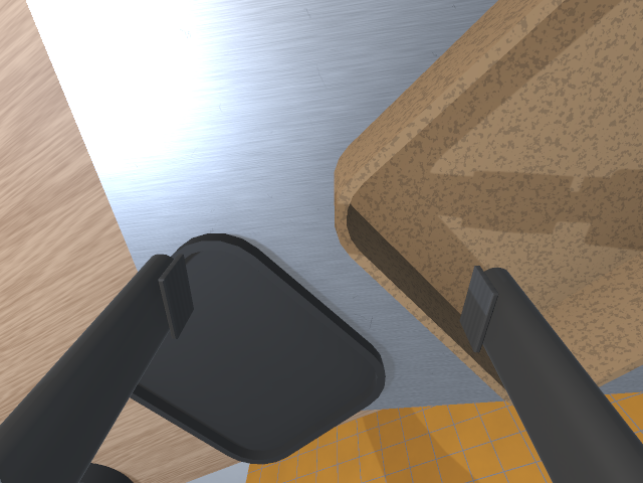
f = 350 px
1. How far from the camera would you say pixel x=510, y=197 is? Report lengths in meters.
0.22 m
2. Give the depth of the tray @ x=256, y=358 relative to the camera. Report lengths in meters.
0.29 m
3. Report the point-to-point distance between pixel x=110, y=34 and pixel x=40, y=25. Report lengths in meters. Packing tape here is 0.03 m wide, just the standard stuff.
0.04 m
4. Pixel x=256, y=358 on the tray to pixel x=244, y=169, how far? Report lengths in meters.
0.16 m
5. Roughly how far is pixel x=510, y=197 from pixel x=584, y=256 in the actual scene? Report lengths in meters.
0.07 m
